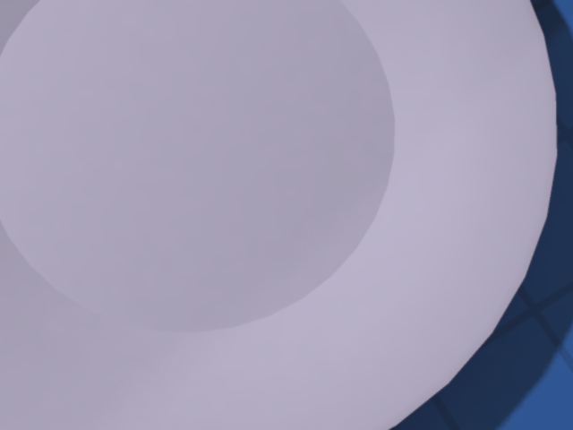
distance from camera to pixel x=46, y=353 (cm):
44.6
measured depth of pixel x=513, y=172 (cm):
45.6
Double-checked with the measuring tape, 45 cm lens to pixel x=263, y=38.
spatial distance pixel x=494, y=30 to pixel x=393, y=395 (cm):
11.7
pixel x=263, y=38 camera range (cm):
45
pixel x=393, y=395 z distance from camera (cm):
40.8
